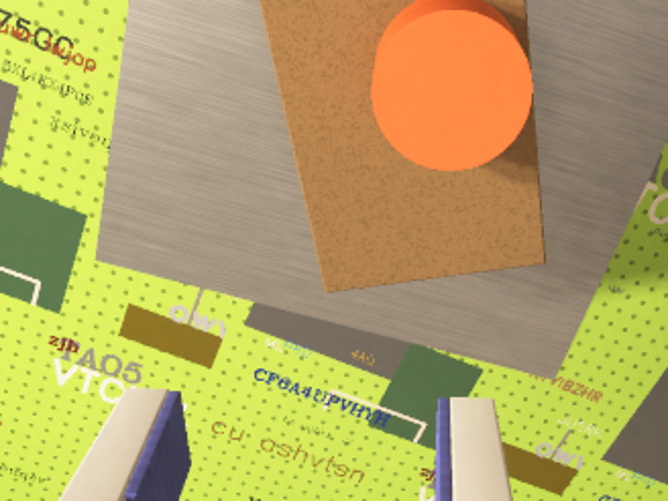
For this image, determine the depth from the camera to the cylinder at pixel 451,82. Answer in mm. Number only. 287
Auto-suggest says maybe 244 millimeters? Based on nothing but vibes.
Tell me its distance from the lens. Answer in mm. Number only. 287
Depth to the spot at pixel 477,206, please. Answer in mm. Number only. 336
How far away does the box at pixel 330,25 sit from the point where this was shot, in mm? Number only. 312
